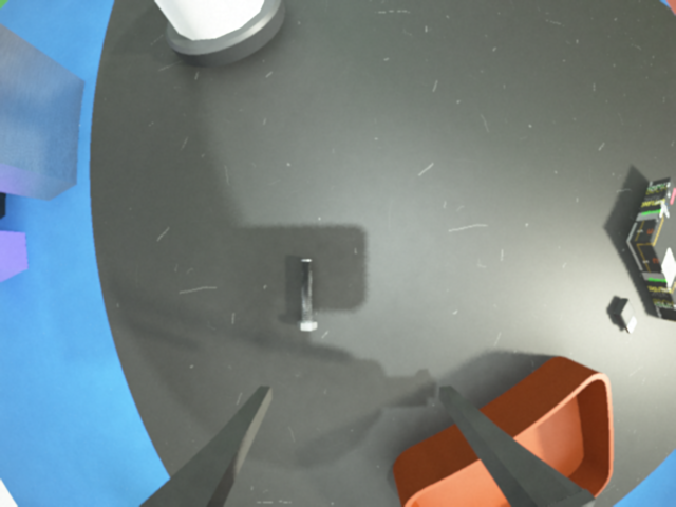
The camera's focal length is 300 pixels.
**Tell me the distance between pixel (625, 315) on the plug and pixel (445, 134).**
approximately 0.203 m

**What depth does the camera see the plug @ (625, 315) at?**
approximately 0.155 m

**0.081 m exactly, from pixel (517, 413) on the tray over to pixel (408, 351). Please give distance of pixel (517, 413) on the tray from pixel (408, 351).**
0.081 m

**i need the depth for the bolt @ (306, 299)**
approximately 0.16 m

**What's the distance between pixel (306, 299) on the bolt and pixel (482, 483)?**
approximately 0.195 m

